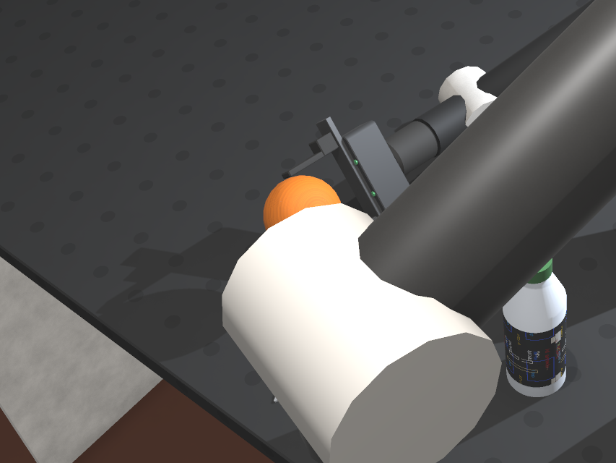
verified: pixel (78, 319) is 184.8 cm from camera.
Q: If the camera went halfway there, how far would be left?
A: That comes to 92.4 cm.
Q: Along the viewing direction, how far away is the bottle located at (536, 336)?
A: 82.8 cm.
